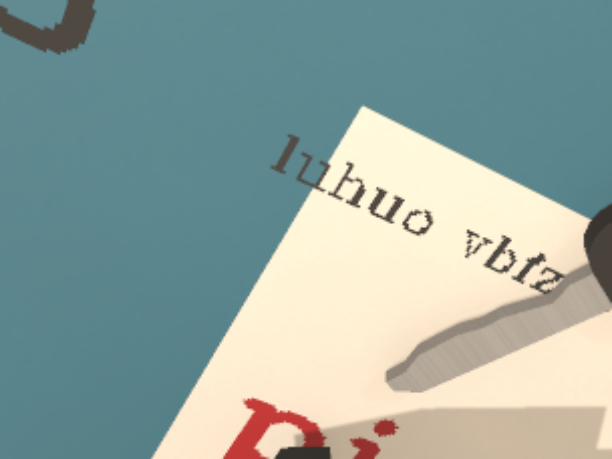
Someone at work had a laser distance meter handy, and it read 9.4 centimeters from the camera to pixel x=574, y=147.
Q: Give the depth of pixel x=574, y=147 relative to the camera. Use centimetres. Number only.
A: 9.4
